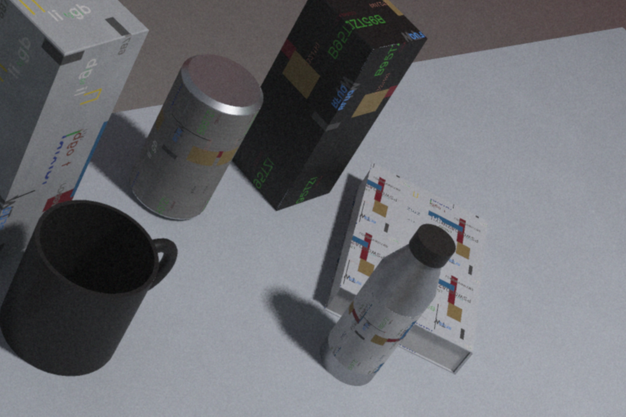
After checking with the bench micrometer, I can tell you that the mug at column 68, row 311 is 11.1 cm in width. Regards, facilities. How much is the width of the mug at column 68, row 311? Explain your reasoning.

Real size = 11.1 cm, as given
So the width is 11.1 cm.
